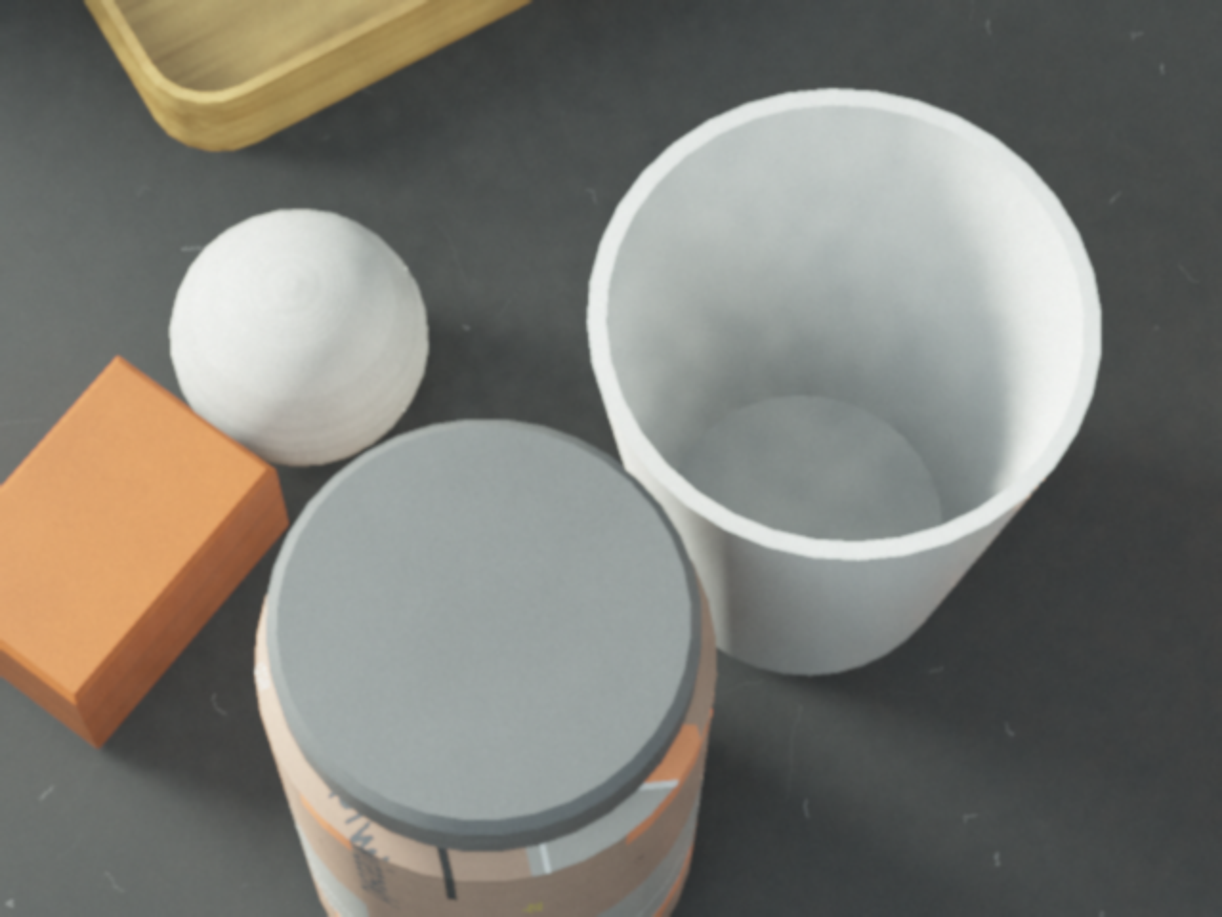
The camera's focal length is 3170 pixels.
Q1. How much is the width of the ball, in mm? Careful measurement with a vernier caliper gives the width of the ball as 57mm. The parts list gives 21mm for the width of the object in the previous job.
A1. 57

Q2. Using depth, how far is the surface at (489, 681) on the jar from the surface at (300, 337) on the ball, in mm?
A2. 150

